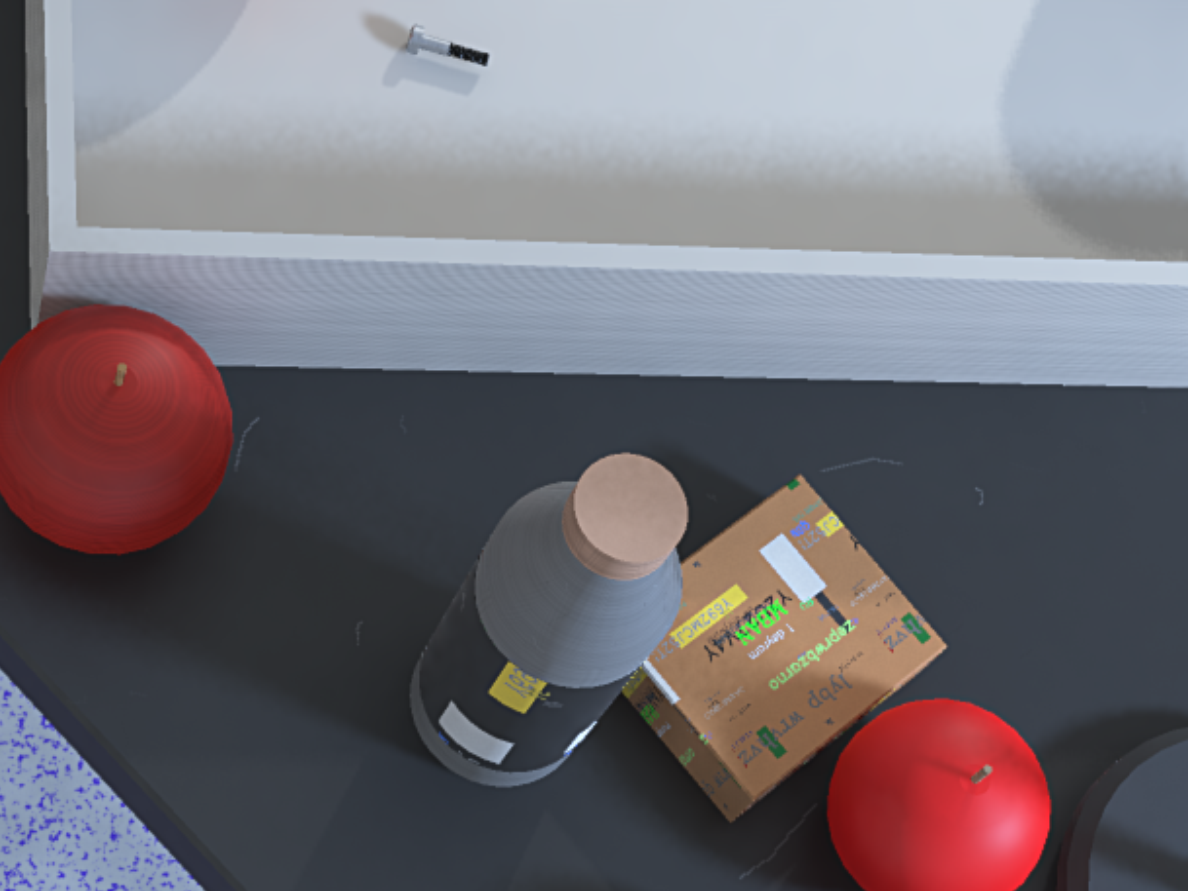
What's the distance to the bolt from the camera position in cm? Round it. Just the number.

96

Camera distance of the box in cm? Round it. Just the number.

89

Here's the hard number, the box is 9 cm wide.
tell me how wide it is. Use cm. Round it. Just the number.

9

